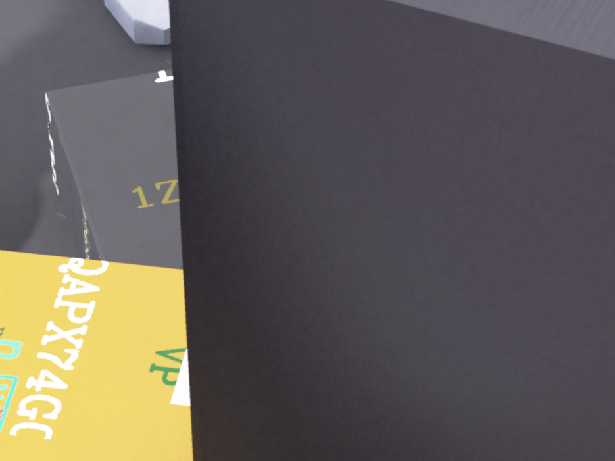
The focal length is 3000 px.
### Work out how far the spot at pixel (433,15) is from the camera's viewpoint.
0.446 m

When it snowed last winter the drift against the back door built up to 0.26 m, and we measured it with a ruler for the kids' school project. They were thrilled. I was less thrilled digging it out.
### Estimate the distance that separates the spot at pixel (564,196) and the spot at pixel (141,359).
0.164 m

